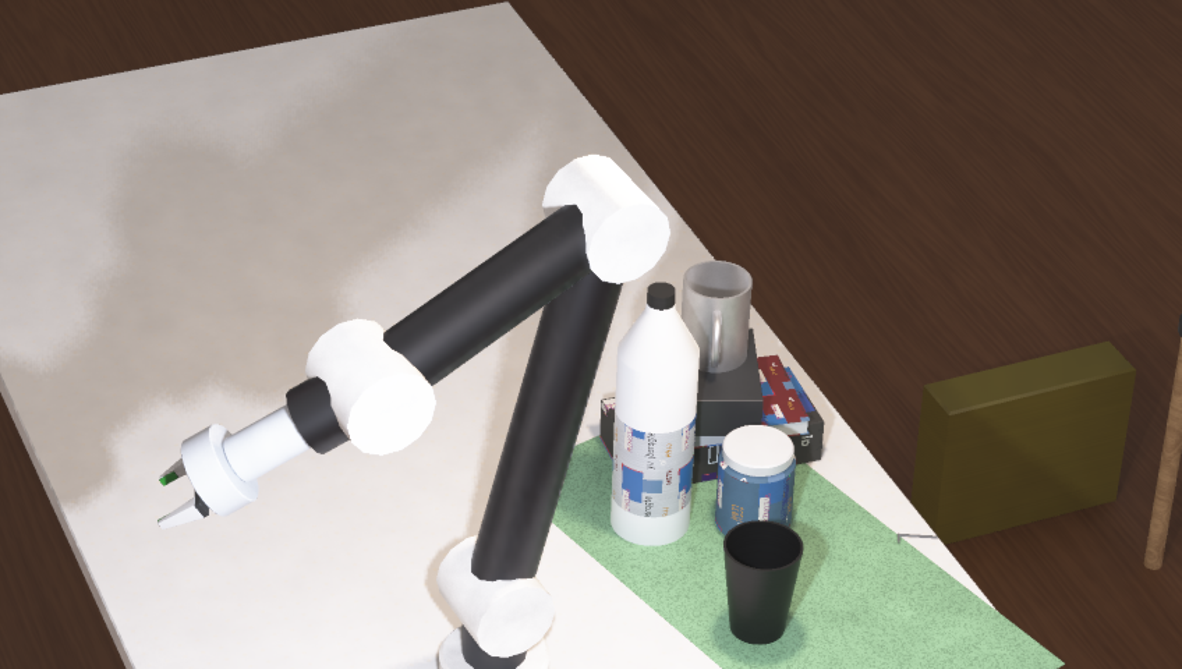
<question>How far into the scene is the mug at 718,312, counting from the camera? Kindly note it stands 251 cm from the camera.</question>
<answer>251 cm</answer>
